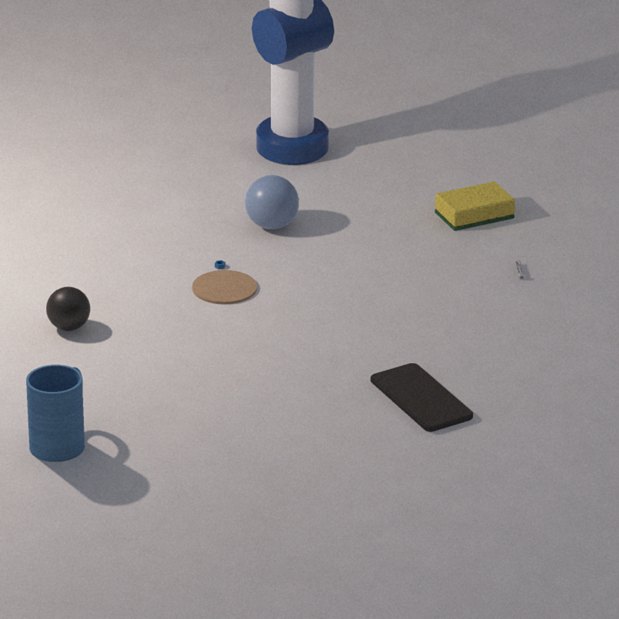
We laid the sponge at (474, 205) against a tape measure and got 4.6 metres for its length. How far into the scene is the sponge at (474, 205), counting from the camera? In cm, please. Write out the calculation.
4.6 metres can't be right, so I'll go by the picture.
Actual span ≈ 10.7 cm
Endpoints: (436, 214), (512, 198)
Apparent span = √((512 - 436)² + (214 - 198)²) = 78 px
Focal length ≈ 2910 px
Distance = focal length · actual span / apparent span = 2910 · 10.7 / 78 = 399.2 cm
